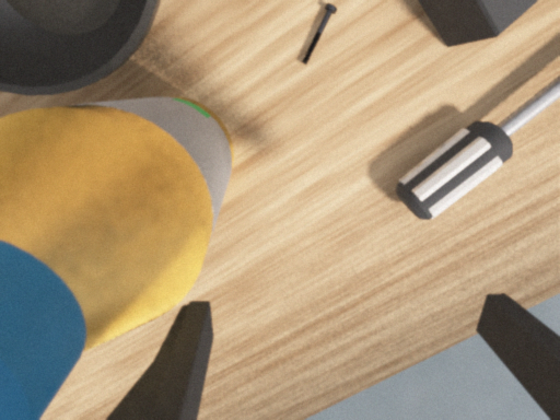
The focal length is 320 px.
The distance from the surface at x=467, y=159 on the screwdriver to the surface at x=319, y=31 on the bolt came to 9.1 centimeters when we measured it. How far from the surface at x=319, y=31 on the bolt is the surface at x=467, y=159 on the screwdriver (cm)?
9.1 centimeters.

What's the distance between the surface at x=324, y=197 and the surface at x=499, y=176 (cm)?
~10.1 centimeters.

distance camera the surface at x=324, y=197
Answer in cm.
~17.8 centimeters.

